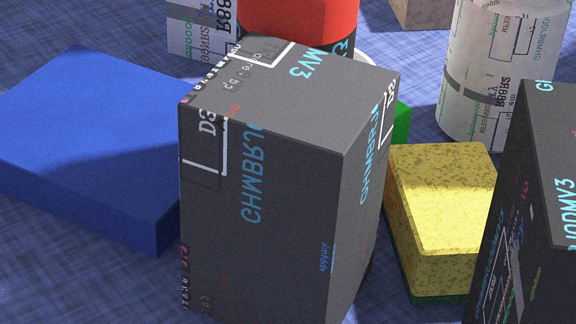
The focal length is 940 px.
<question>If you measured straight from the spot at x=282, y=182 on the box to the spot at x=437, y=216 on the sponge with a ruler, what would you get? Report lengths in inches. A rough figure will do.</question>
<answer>4</answer>
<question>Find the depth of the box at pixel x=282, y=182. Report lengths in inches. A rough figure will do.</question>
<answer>15</answer>
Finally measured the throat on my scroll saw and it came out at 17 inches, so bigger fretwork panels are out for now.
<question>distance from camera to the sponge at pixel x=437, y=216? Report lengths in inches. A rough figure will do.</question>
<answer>18</answer>
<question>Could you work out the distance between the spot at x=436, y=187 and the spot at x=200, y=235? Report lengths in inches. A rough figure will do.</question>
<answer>5</answer>
